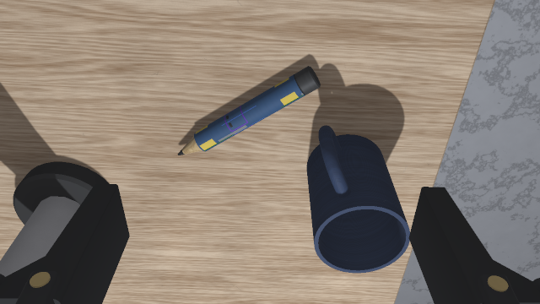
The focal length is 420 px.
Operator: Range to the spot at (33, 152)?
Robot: 36.6 cm
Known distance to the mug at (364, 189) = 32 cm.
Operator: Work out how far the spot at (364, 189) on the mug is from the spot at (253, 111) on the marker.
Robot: 11.1 cm
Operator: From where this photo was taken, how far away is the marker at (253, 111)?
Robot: 35.1 cm
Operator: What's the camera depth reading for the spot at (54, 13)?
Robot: 32.5 cm
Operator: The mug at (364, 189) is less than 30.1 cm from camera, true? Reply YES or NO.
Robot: NO
